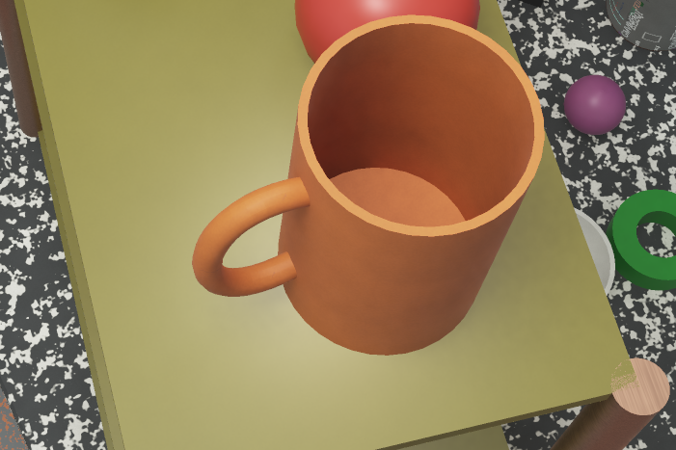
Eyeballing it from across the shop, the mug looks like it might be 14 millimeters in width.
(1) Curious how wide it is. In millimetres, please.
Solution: Around 75 millimeters across.
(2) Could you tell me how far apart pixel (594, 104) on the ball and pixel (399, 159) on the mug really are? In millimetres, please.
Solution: 482 millimeters
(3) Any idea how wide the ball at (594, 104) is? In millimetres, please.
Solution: Somewhere near 38 millimeters.
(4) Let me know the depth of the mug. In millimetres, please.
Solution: Depth: 597 millimeters.
